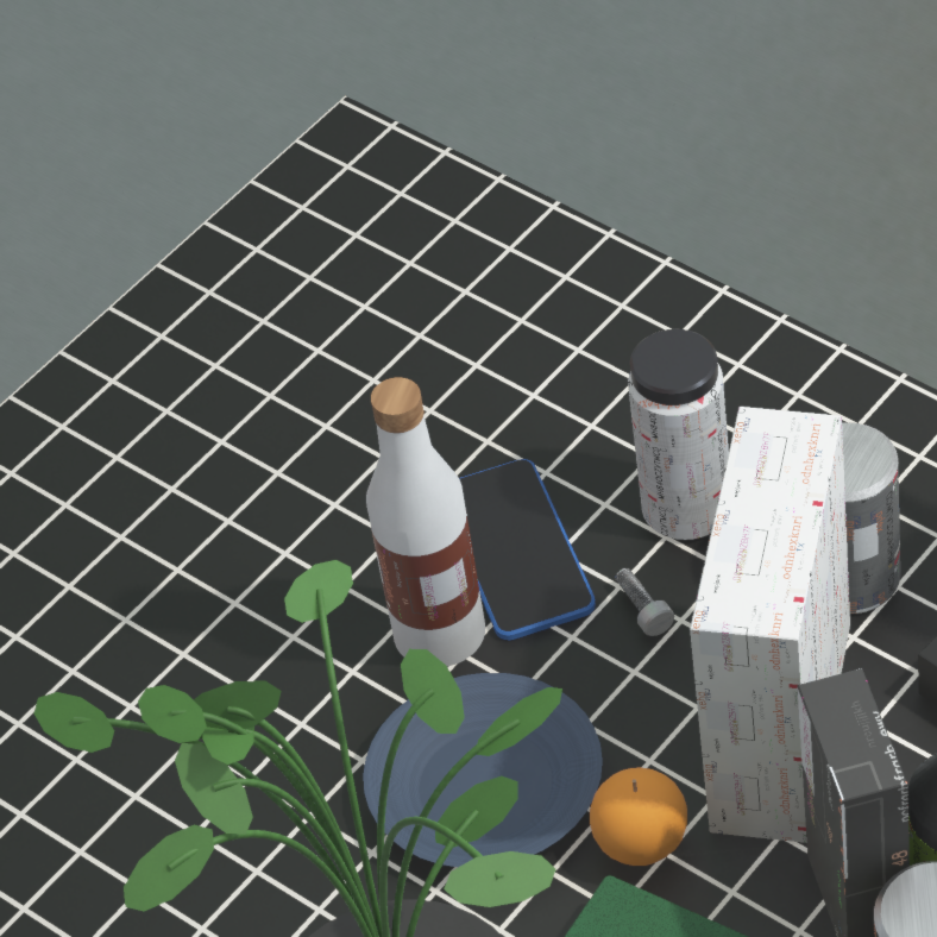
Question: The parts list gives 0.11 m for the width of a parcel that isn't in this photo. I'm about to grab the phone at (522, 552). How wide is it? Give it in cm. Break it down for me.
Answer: Distance ≈ 231.0 cm
Edge pixels: (474, 563), (564, 532)
Span in the image = √((564 - 474)² + (563 - 532)²) = 95 px
Focal length ≈ 3490 px
Physical span = distance × span in the image / focal length = 231.0 × 95 / 3490 = 6.3 cm
